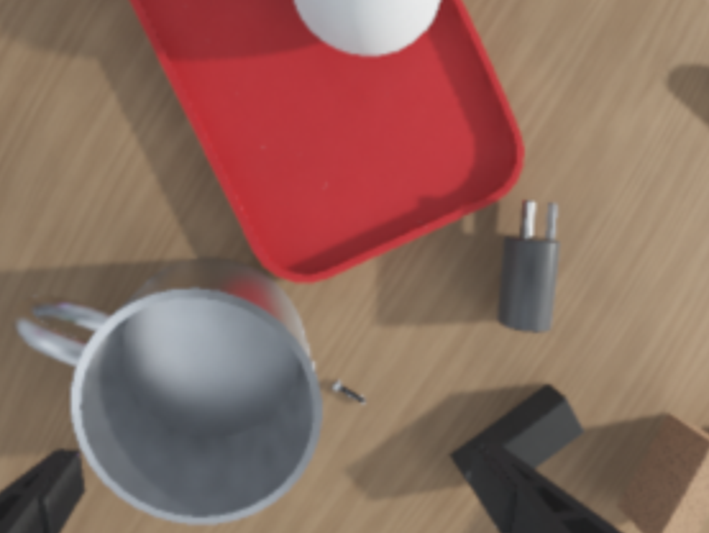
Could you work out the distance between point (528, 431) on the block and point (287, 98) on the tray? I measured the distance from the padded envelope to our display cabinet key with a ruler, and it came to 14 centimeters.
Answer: ~18.3 centimeters
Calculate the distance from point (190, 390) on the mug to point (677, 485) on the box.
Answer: ~25 centimeters
